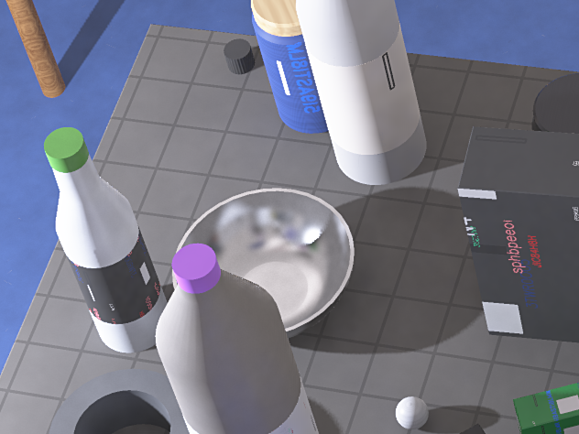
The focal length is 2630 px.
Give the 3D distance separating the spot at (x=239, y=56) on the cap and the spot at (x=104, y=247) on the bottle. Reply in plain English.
Just about 0.32 m.
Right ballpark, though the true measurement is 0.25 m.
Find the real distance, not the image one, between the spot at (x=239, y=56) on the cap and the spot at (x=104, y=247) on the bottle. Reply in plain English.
I get 0.25 m.
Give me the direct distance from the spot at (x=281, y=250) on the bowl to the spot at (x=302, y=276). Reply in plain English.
I get 0.03 m.
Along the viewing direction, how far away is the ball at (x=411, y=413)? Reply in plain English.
1.58 m.
